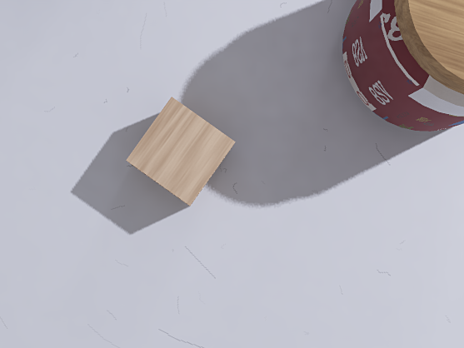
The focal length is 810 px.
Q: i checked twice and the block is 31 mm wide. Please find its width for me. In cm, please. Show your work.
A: True size = 3.1 cm (from the question)
So the width is 3.1 cm.
